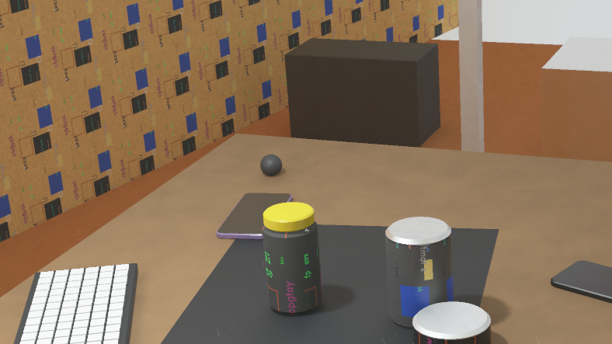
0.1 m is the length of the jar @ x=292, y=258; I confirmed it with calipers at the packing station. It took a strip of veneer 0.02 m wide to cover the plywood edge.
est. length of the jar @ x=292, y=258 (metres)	0.1
